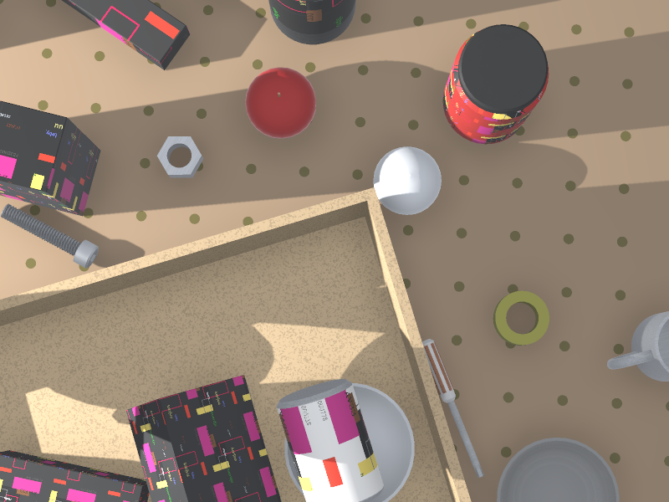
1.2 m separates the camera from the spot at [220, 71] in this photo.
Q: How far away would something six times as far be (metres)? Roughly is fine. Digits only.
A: 7.2
